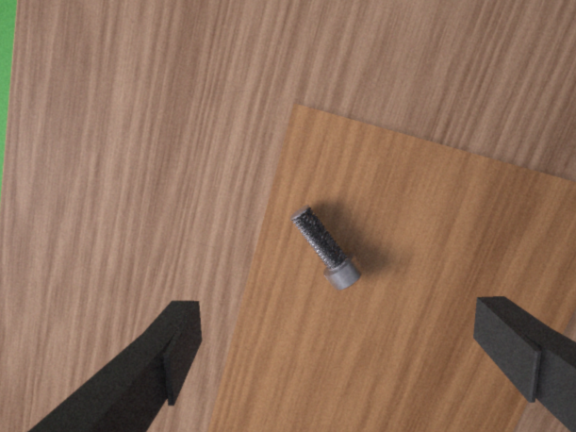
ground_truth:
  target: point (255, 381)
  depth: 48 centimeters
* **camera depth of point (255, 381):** 48 centimeters
